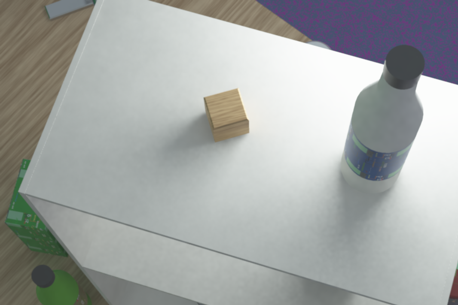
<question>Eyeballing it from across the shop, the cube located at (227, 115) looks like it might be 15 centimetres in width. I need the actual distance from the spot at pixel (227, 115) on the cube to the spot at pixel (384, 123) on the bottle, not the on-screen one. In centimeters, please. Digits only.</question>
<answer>19.3</answer>
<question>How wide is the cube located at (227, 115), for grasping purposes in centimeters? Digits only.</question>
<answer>3.8</answer>
